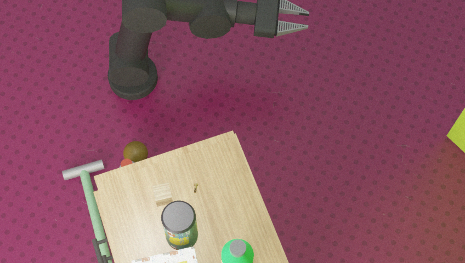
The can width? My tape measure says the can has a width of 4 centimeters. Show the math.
Physical span ~ 4.0 cm (as stated)
There's nothing to calculate: the width is 4.0 cm.
